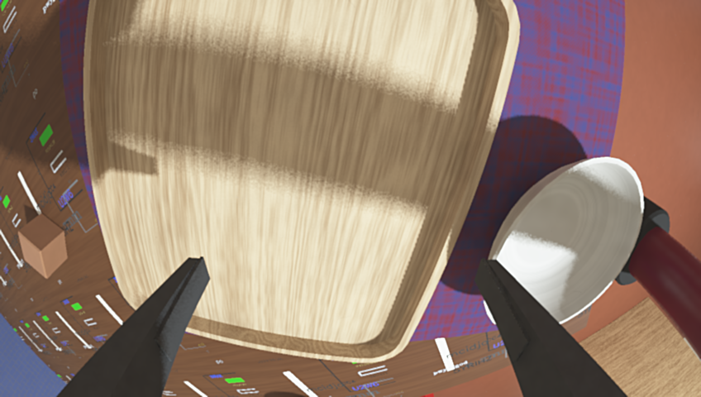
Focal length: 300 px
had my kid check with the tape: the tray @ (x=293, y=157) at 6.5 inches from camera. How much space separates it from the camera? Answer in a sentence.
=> Along the camera's viewing axis, the tray @ (x=293, y=157) is 6.5 inches out.
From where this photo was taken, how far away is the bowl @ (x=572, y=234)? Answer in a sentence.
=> The range from the camera to the bowl @ (x=572, y=234) is 7.6 inches.
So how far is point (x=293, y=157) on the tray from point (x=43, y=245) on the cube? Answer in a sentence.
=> Point (x=293, y=157) on the tray and point (x=43, y=245) on the cube are 9.9 inches apart.
